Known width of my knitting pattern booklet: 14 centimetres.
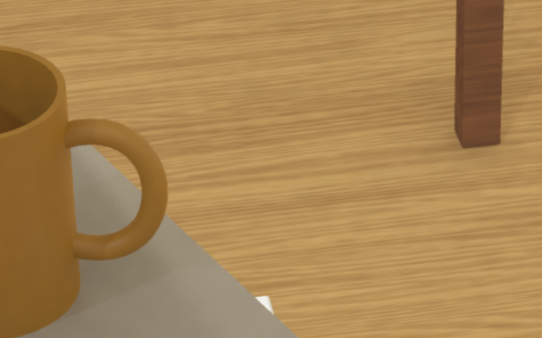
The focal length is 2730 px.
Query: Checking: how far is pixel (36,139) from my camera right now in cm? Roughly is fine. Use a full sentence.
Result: Pixel (36,139) is at a depth of 99 centimetres.
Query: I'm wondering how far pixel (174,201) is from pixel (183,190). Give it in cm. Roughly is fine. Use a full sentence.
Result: Going straight from pixel (183,190) to pixel (174,201) covers 3 centimetres.
